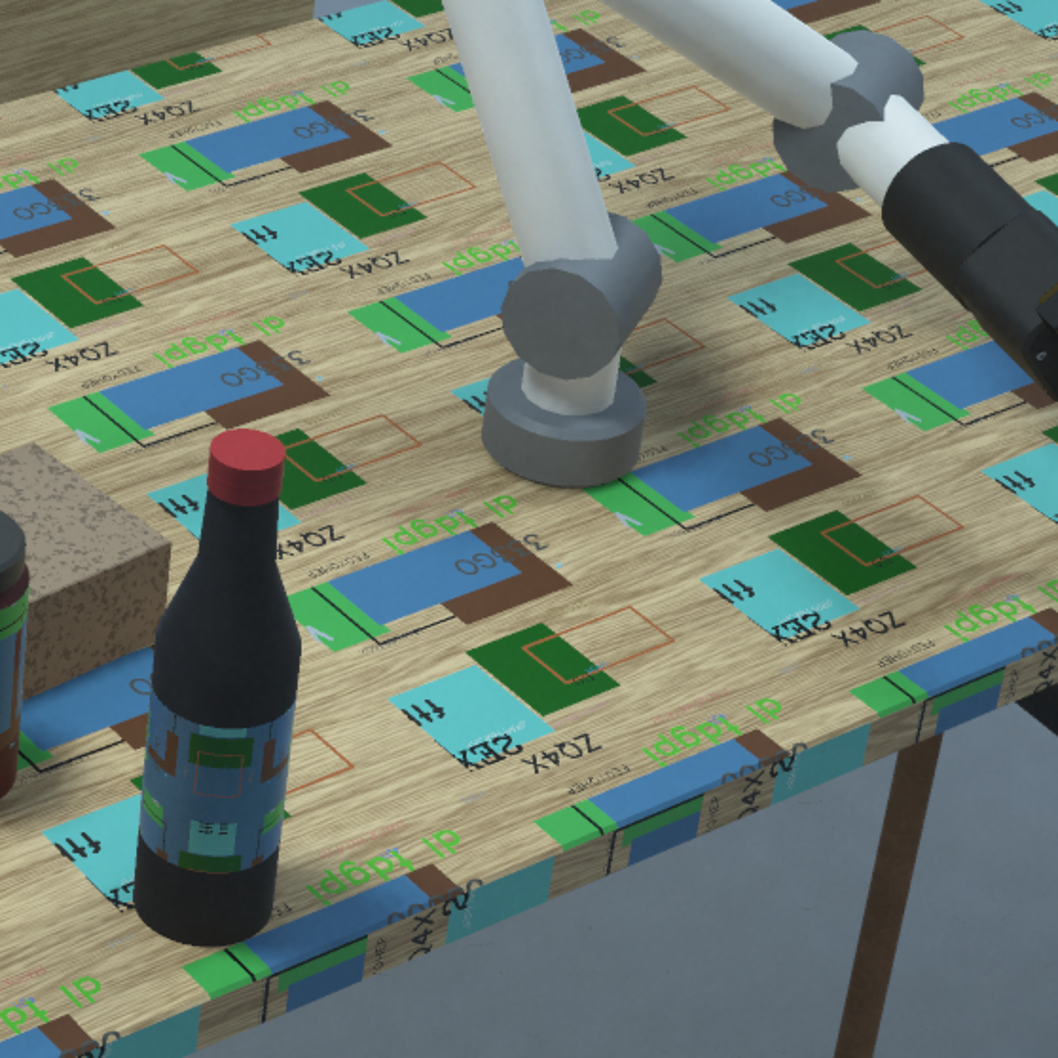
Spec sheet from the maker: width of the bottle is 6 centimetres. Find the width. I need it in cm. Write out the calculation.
Physical size: about 6.0 cm, as given
Answer: 6.0 cm
